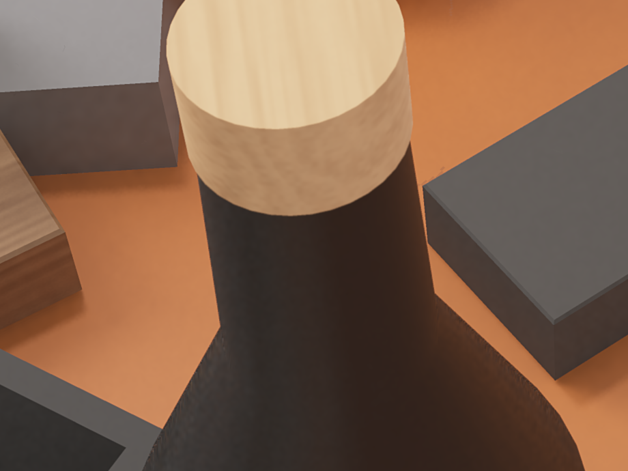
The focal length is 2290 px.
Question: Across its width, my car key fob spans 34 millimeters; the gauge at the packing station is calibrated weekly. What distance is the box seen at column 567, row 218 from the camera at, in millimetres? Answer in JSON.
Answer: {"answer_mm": 611}

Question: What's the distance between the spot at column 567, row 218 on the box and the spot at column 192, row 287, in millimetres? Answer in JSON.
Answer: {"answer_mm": 108}

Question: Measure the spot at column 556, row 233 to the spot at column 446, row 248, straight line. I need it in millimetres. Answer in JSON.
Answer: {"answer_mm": 37}

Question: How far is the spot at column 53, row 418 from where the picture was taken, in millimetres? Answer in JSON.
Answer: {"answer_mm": 534}

